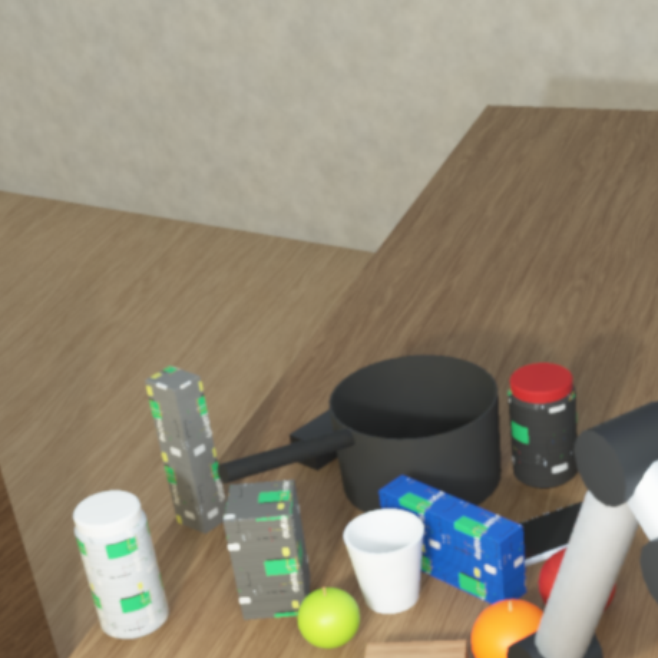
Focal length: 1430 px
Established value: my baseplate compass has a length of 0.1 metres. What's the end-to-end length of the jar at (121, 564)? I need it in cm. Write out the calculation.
Distance ≈ 148.8 cm
Edge pixels: (102, 494), (138, 637)
Size in the image = √((138 − 102)² + (637 − 494)²) = 147 px
Physical size = distance × size in the image / focal length = 148.8 × 147 / 1430 = 15.3 cm
